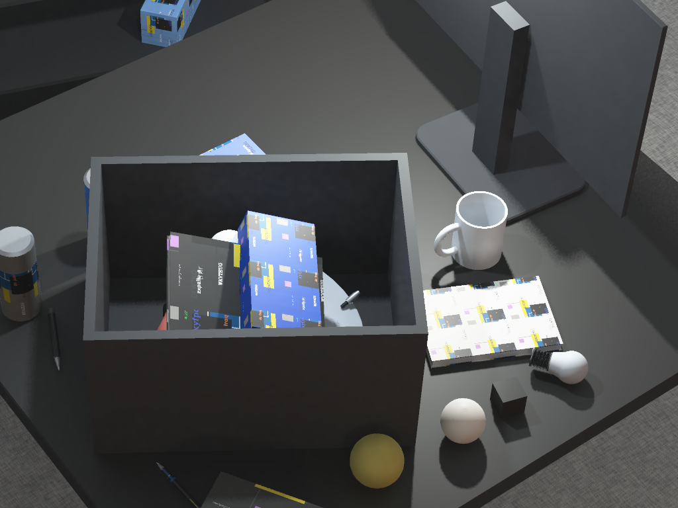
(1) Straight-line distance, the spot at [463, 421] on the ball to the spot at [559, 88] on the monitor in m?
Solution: They're about 0.47 m apart.
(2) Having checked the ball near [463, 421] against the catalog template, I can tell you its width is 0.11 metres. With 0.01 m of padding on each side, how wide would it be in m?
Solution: That would be 0.13 m.
